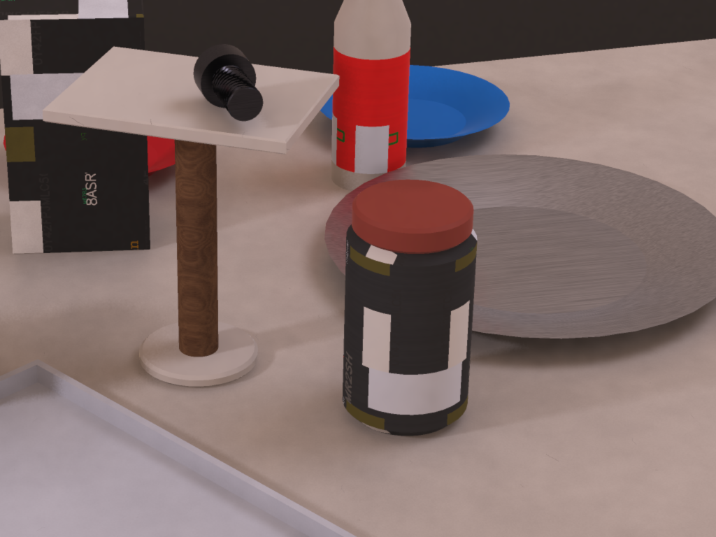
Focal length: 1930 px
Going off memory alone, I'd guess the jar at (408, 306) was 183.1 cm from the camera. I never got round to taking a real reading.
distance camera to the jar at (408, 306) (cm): 103.1
